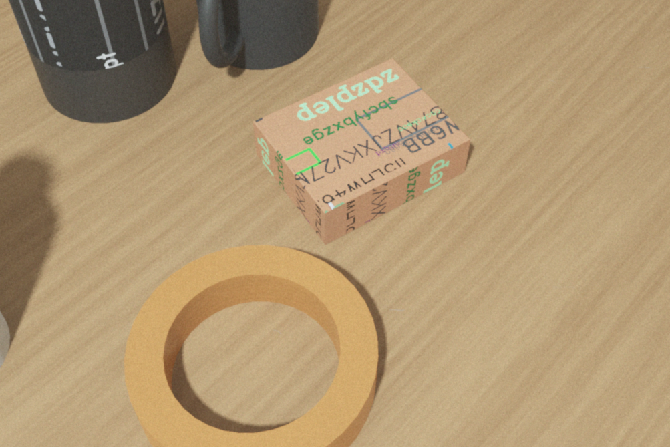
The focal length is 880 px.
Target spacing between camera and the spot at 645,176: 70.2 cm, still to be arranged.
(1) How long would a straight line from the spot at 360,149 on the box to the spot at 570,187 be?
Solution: 11.6 cm
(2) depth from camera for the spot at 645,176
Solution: 46.9 cm
